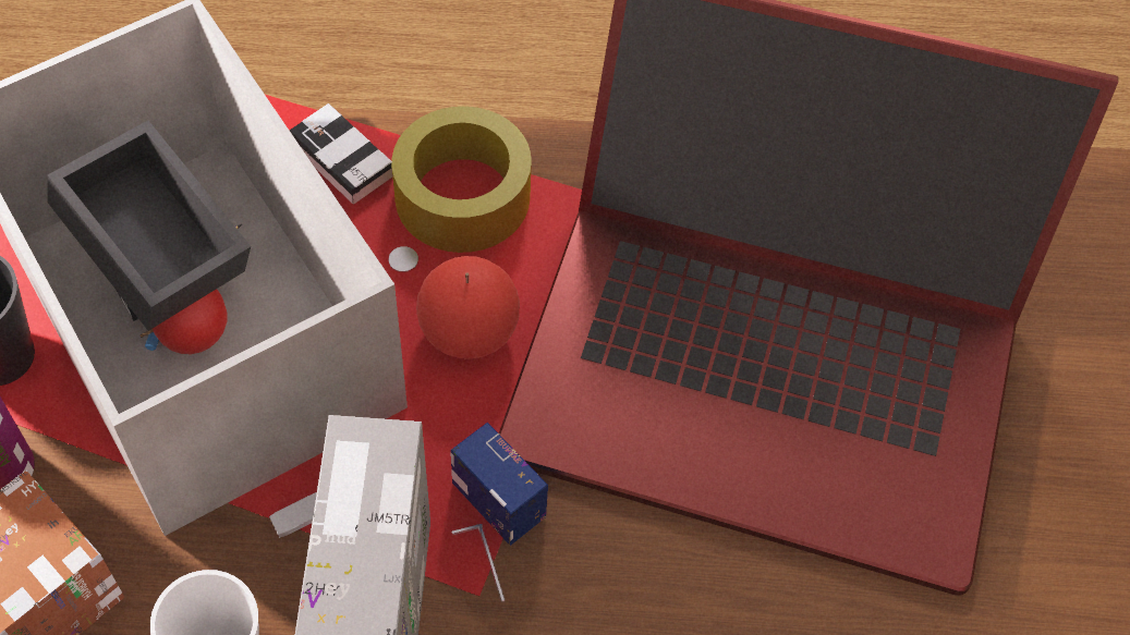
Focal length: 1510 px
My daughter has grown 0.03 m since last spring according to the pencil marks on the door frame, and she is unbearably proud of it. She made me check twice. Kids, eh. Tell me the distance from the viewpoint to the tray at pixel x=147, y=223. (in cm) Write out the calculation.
Actual size: about 13.3 cm
Opposite edges: (92, 151), (205, 295)
Size in pixels = sqrt((205 - 92)^2 + (295 - 151)^2) = 183 px
Depth = focal length * actual size / size in pixels = 1510 * 13.3 / 183 = 109.7 cm
